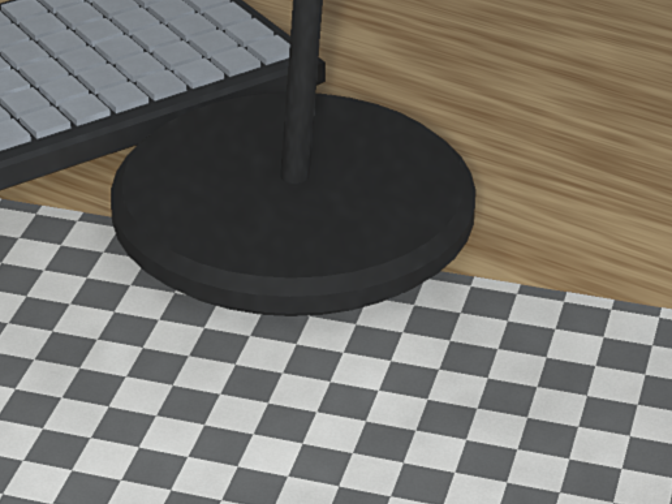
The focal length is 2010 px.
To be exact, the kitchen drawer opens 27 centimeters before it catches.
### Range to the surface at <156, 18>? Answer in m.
0.932 m.

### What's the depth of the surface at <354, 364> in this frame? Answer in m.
0.743 m.

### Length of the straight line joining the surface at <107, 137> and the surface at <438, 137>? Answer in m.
0.14 m.

